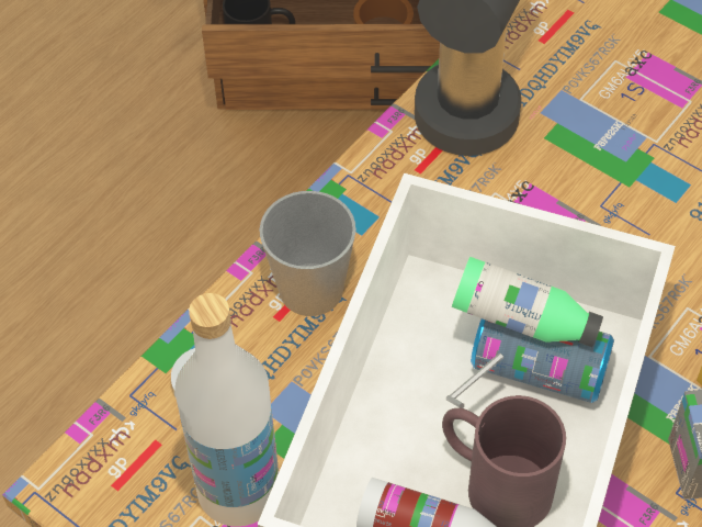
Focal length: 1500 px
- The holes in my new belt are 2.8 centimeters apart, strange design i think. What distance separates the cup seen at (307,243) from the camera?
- Around 148.1 centimeters.
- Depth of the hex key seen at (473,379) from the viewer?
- Around 133.3 centimeters.
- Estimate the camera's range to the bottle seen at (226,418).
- Around 119 centimeters.
